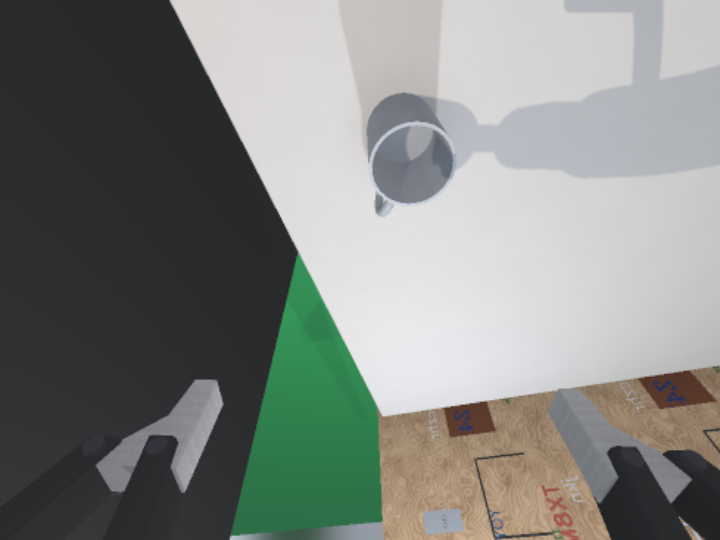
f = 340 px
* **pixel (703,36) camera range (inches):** 13
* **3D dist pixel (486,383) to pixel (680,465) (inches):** 26.5
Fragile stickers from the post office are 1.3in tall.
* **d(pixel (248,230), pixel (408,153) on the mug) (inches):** 31.8
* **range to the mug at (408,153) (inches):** 15.7
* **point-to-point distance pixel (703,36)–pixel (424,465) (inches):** 29.2
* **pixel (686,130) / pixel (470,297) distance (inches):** 12.8
